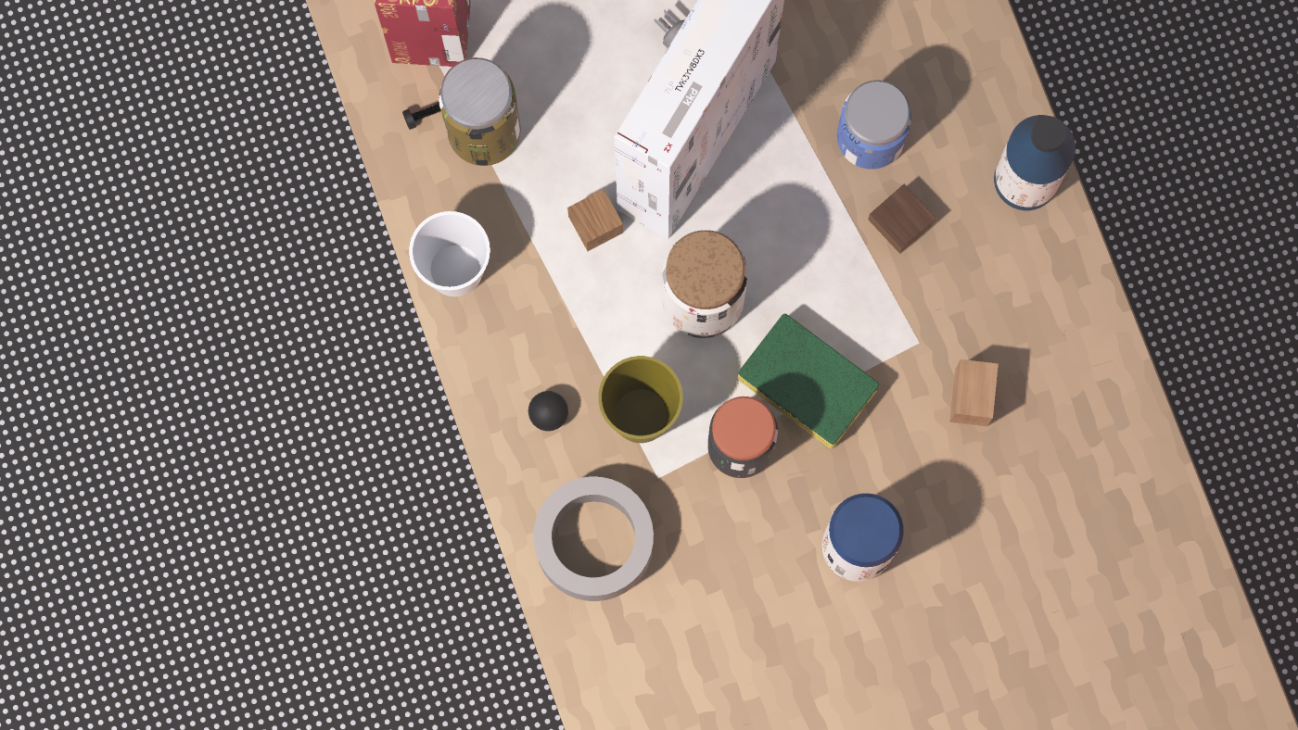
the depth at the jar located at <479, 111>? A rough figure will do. 276 centimeters.
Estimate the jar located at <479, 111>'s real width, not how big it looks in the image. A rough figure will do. 7 centimeters.
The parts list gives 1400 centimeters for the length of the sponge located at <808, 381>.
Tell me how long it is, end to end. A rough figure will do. About 11 centimeters, going by the photo. Is 1400 centimeters a typo?
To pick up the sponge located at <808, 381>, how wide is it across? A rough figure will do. 8 centimeters.
